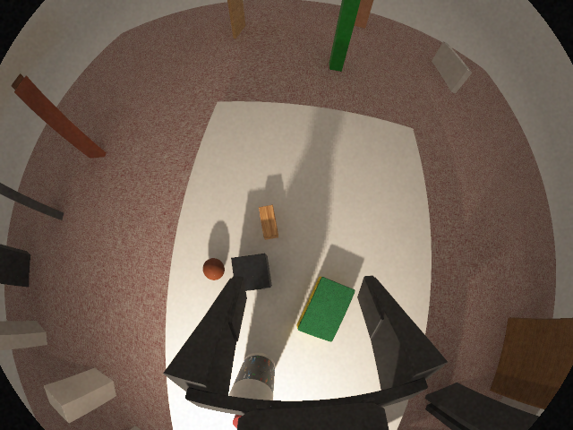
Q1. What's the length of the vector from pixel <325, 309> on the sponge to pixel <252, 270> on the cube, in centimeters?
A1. I'd say 14.9 centimetres.

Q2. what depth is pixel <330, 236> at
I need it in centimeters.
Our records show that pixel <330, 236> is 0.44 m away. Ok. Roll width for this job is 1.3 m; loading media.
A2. 44 centimetres from the camera.

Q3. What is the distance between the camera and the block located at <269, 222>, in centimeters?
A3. 41 centimetres from the camera.

